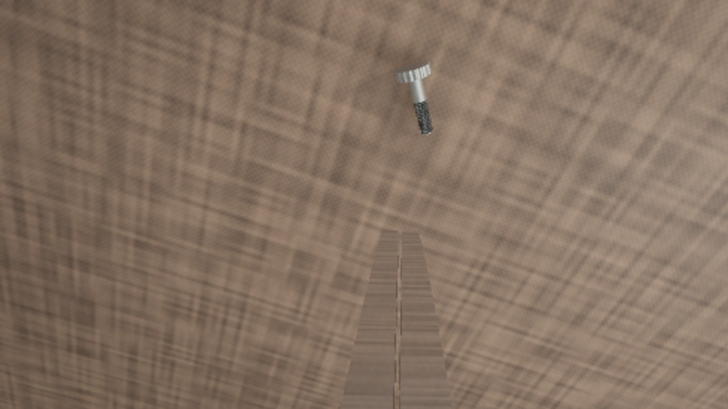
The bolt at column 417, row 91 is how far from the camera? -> 7 inches
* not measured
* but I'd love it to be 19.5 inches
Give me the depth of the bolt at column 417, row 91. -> 7 inches
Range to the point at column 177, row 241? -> 9.6 inches
